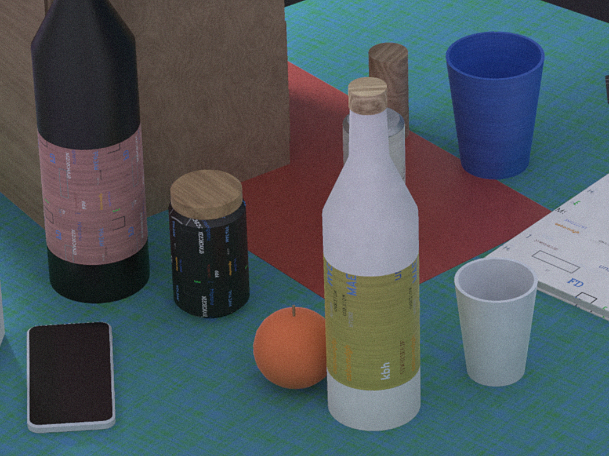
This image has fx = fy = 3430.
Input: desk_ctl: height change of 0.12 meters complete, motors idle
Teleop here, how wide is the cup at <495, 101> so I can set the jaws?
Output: Approx. 0.08 meters.
